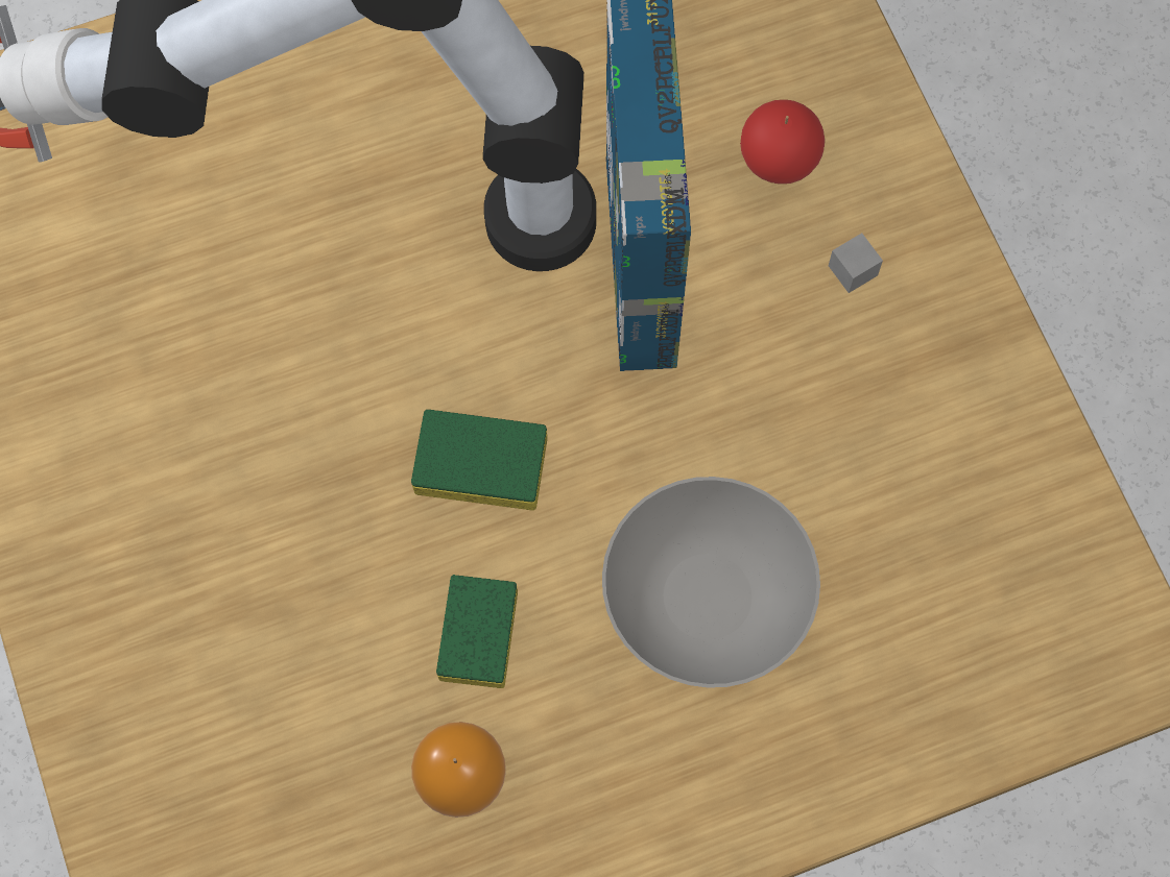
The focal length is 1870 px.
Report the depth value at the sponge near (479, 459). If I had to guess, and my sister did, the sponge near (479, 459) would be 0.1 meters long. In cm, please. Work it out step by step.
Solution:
Physical size ~ 10.8 cm
Endpoints: (417, 451), (542, 468)
Size in pixels = sqrt((542 - 417)**2 + (468 - 451)**2) = 126 px
Distance from the camera = focal length * physical size / size in pixels = 1870 * 10.8 / 126 = 160.3 cm
